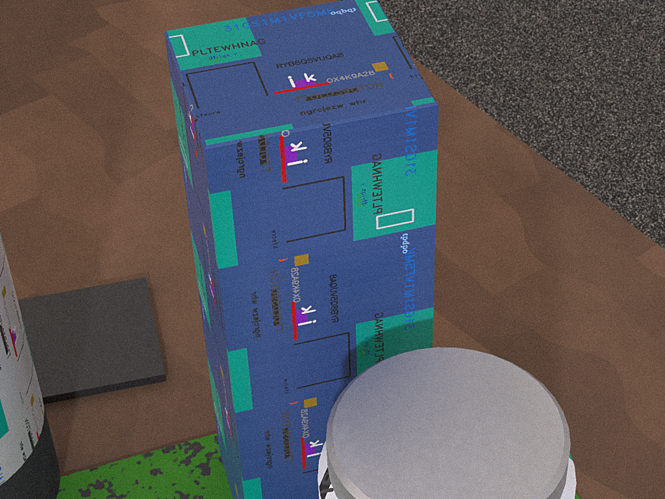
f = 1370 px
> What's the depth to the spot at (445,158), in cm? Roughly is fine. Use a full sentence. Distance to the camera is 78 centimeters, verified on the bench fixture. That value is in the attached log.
The distance between the lens and the spot at (445,158) is 78 centimeters.
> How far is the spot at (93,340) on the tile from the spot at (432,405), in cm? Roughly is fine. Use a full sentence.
As the crow flies, the spot at (93,340) on the tile to the spot at (432,405) is 27 centimeters.
